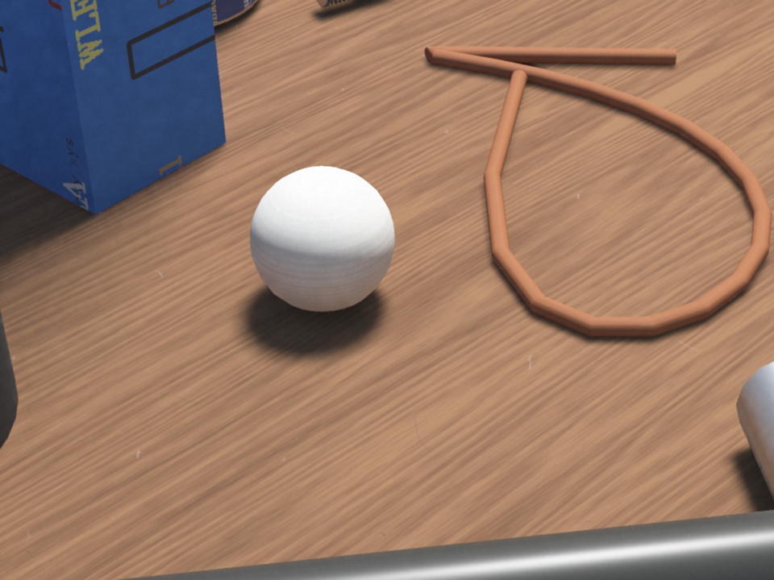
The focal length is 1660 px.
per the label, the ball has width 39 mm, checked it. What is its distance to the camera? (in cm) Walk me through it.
True span: about 3.9 cm (as stated)
Edge pixels: (250, 239), (393, 239)
Span in pixels = 393 - 250 = 143 px
Depth = focal length * true span / span in pixels = 1660 * 3.9 / 143 = 45.3 cm
